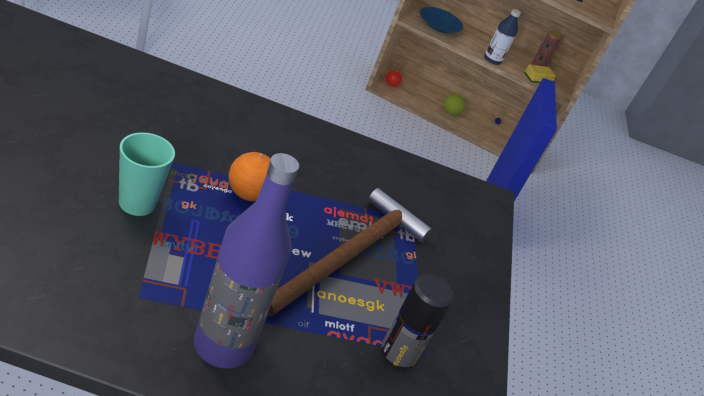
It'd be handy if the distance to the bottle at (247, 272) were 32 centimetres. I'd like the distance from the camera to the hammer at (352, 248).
118 centimetres
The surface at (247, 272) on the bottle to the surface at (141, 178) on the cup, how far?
28 centimetres
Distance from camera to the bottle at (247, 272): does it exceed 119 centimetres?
no
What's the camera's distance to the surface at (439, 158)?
283 centimetres
